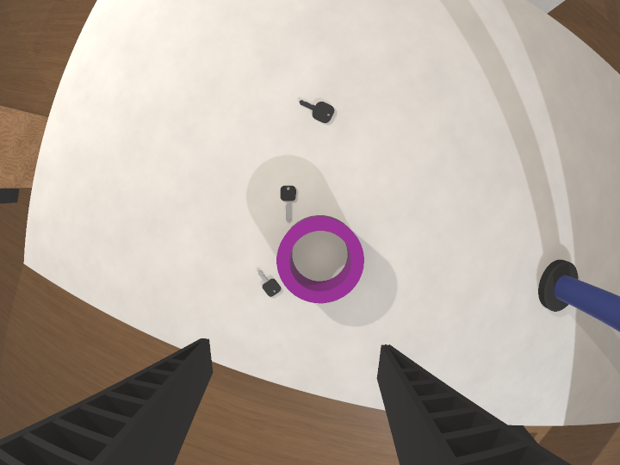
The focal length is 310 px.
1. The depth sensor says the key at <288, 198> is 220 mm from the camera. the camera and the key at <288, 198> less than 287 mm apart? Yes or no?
yes
